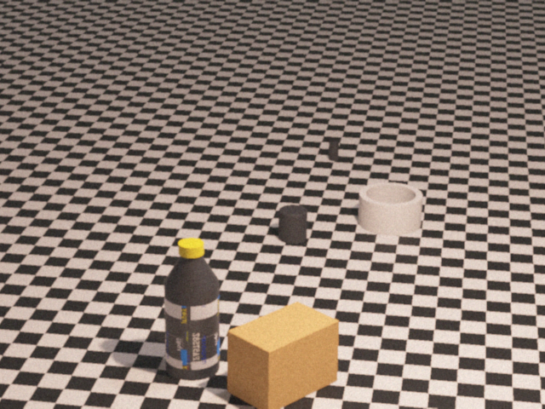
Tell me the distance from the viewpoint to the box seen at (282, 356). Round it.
5 feet.
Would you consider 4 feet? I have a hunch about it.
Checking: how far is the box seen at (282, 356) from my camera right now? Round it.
5 feet.
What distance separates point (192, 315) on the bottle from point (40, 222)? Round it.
2 feet.
